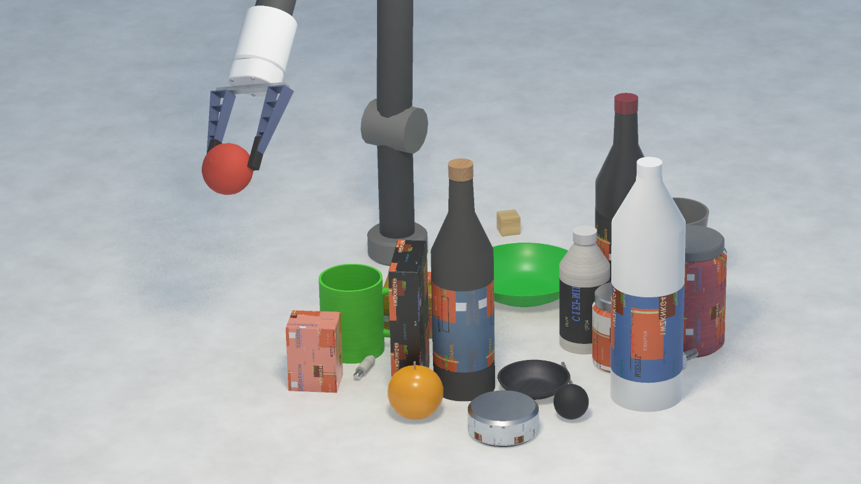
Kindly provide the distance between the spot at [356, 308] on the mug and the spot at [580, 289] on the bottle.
0.28 meters
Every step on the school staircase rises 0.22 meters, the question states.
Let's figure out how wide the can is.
0.08 meters
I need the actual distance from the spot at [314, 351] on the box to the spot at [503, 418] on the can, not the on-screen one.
0.27 meters
